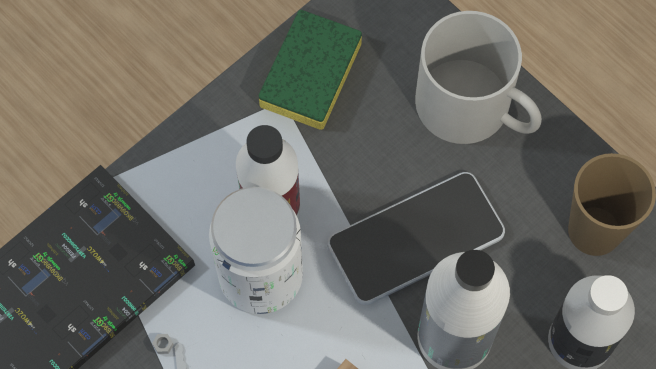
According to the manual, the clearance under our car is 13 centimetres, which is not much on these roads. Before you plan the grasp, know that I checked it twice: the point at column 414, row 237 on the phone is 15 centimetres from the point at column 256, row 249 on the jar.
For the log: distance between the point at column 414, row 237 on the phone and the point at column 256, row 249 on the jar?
15 centimetres
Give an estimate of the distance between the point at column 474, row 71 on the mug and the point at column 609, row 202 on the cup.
14 centimetres
